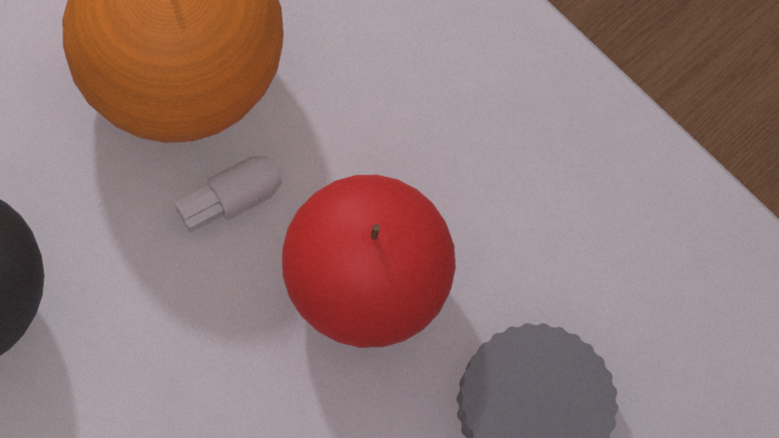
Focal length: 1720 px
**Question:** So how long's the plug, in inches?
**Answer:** Somewhere around 1.6 in.

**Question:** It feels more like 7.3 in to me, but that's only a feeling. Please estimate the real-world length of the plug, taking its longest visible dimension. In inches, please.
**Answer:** Roughly 1.6 in.

